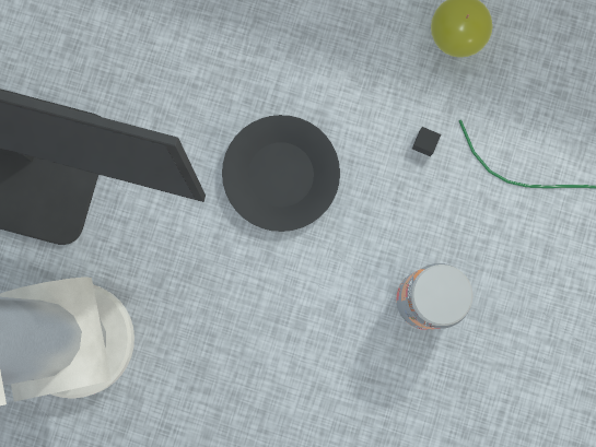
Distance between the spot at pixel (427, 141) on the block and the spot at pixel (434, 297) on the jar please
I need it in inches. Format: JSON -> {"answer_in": 8.8}
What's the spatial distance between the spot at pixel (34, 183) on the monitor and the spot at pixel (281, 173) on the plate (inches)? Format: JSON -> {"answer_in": 12.1}
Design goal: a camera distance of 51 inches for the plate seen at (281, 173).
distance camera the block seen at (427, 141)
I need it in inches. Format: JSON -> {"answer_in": 49.8}
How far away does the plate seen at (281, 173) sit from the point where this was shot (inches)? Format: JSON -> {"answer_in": 50.3}
